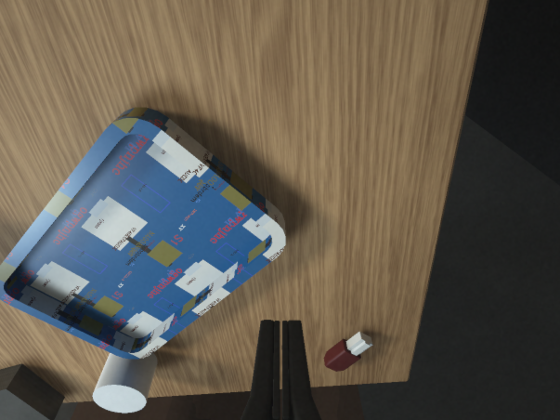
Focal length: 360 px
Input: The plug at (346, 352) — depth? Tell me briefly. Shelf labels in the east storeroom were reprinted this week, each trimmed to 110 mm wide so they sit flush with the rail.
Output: Depth: 264 mm.
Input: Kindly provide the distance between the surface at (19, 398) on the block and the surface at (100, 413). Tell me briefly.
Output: That's roughly 467 mm.
